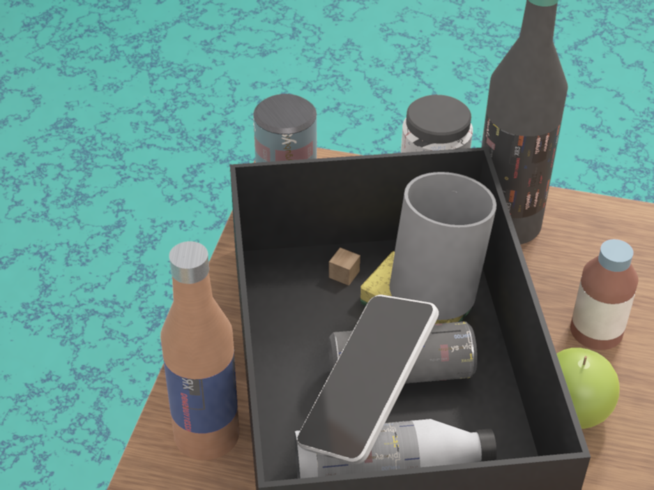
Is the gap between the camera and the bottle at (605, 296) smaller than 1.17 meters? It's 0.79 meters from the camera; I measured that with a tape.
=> Yes.
